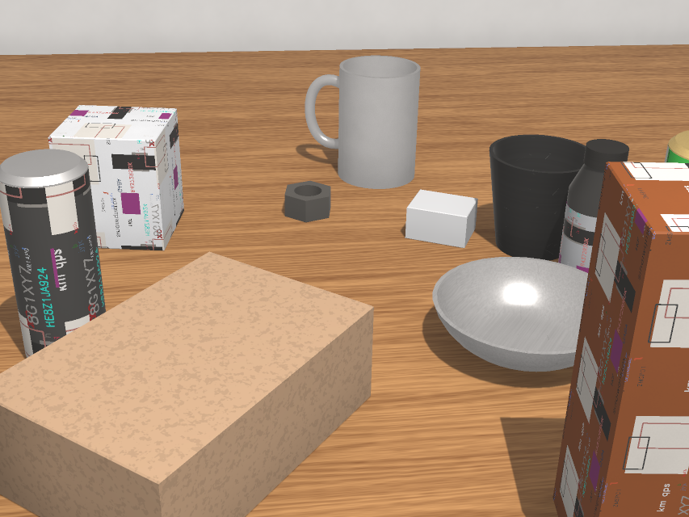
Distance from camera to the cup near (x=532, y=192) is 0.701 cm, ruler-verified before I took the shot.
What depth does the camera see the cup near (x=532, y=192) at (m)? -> It looks closer to 0.701 m, so I'd double-check that 0.701 cm.
